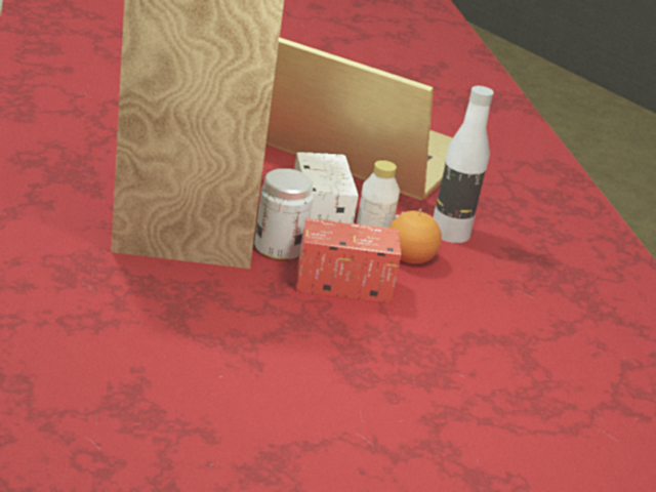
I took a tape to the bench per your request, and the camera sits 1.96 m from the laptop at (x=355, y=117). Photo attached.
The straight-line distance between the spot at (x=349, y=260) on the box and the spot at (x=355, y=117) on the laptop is 0.37 m.
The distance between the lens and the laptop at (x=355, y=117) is 1.96 m.
